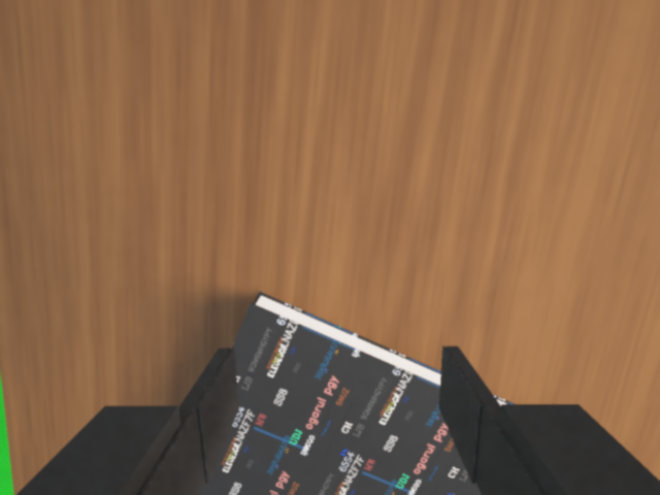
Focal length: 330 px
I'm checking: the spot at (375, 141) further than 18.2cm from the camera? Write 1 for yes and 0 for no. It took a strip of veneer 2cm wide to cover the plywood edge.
0
